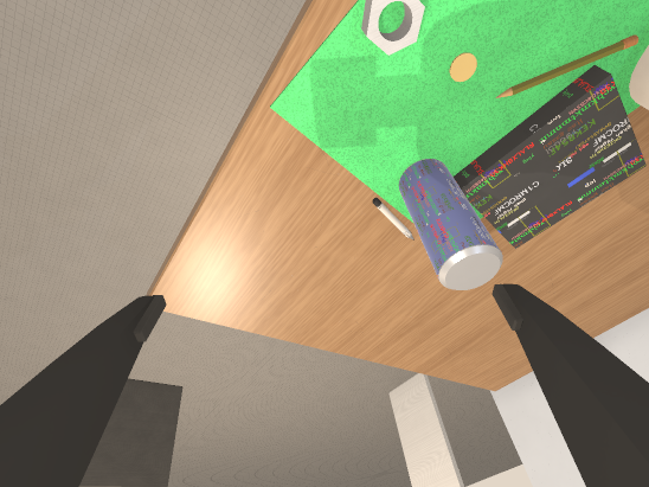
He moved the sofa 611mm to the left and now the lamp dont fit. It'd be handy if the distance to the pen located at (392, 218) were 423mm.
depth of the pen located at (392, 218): 416mm
